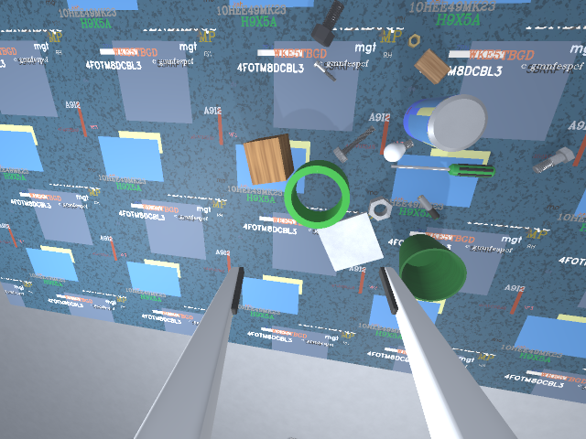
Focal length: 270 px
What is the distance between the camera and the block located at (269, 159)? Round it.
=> 37 centimeters
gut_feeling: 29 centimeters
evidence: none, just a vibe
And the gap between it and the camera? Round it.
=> 37 centimeters
